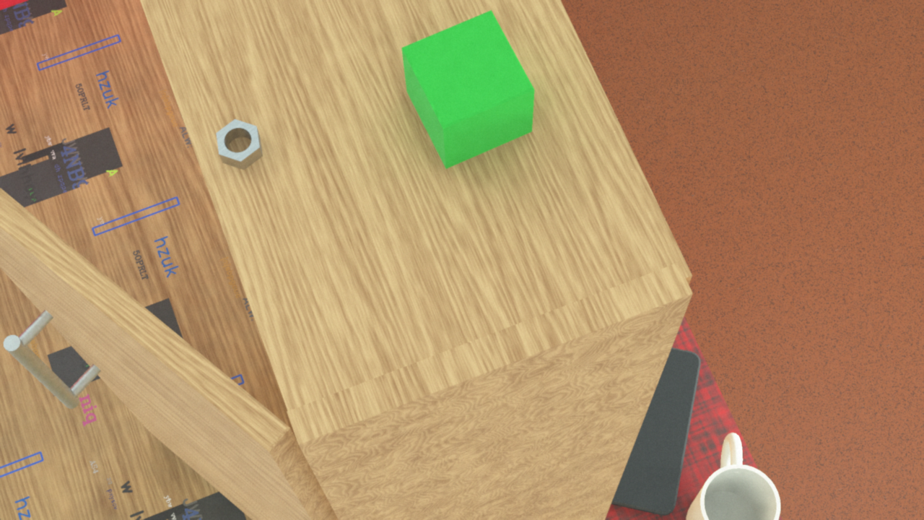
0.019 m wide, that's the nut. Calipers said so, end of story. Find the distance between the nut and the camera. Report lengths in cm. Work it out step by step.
Physical size ≈ 1.9 cm (given)
Endpoints: (218, 147), (260, 141)
Apparent size = √((260 − 218)² + (147 − 141)²) = 42 px
Focal length ≈ 1460 px
Depth = focal length × physical size / apparent size = 1460 × 1.9 / 42 = 66.0 cm
